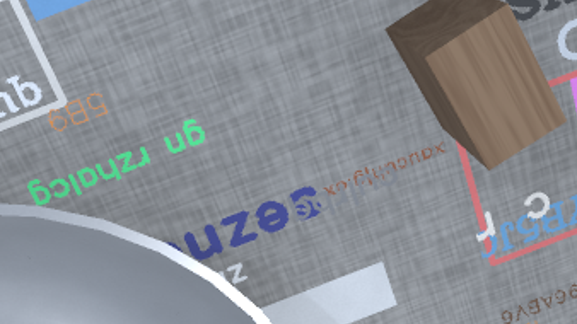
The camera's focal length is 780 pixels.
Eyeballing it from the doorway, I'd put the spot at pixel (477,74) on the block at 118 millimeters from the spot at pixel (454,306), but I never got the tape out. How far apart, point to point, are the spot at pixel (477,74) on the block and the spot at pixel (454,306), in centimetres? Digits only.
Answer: 9.7
